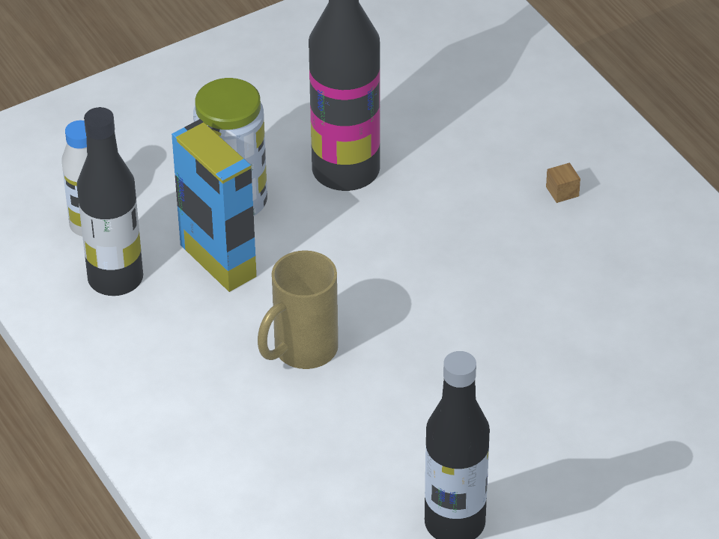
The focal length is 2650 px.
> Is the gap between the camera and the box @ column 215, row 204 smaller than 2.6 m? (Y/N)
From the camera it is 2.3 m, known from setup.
Y.
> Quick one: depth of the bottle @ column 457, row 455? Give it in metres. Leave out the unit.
2.1
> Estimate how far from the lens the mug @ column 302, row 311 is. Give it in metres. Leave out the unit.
2.2
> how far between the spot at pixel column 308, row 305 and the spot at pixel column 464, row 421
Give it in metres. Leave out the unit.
0.2
